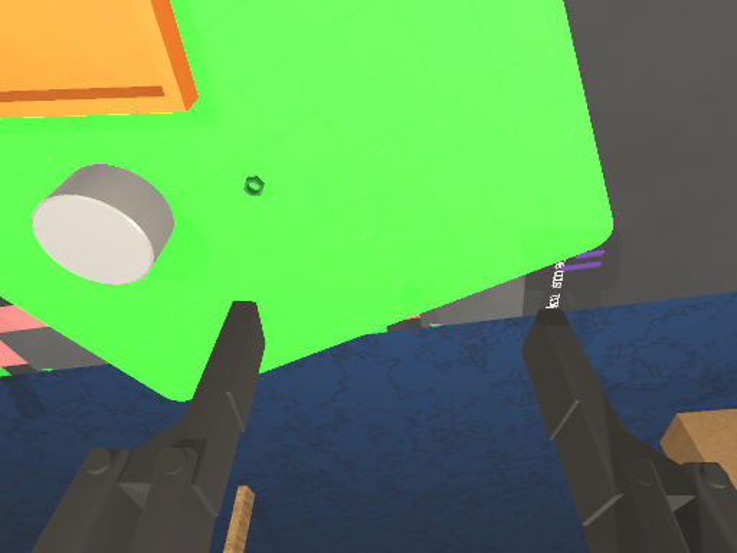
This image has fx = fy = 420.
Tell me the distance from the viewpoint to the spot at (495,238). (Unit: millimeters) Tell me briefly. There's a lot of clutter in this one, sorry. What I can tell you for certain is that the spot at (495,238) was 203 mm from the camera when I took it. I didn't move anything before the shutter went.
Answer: Depth: 203 mm.
